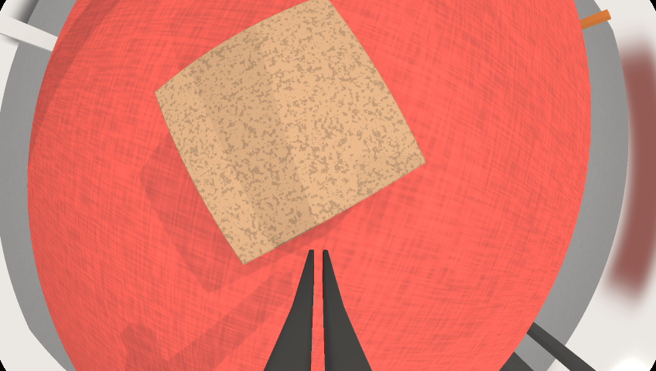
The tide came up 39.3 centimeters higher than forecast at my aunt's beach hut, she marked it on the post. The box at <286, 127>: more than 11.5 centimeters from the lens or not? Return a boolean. False
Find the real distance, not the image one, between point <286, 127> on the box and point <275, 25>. Estimated: 4.8 centimeters.
